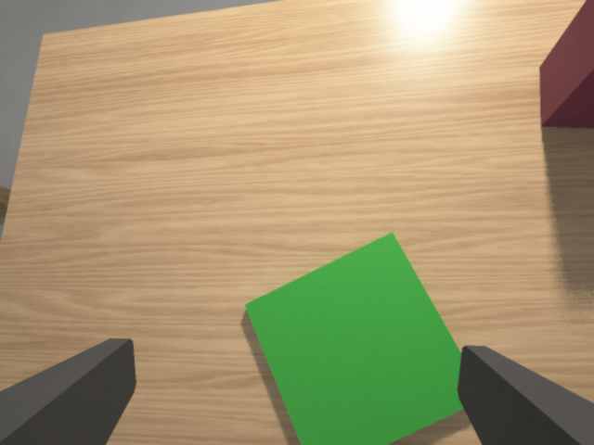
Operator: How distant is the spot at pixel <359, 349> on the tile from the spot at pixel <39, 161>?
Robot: 26.7 centimetres
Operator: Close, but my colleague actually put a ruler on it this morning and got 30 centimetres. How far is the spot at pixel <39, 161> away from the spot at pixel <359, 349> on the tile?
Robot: 30 centimetres
